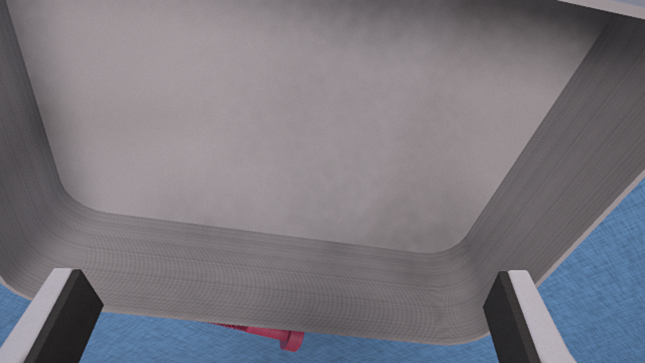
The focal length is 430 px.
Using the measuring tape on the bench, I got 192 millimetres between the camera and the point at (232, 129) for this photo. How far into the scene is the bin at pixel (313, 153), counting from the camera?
That's 201 millimetres.
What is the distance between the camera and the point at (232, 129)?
192 millimetres, as you mentioned.
